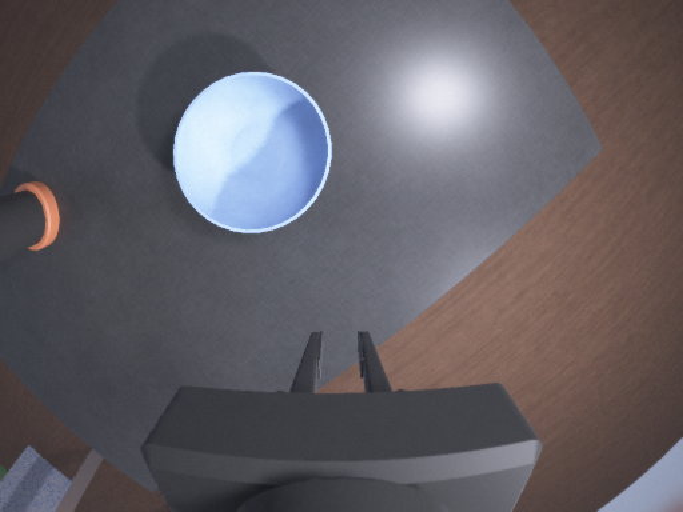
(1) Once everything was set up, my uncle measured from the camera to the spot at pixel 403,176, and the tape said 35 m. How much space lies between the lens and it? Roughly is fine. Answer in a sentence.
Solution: About 35 cm, going by the photo. Is 35 m a typo?
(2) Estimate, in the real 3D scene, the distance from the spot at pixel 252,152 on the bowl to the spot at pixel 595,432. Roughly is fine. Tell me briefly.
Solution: approx 281 cm
